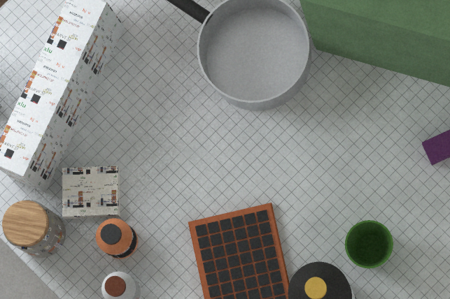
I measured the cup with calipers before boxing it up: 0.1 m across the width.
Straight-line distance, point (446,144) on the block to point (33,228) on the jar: 0.87 m.
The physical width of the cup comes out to 0.1 m.
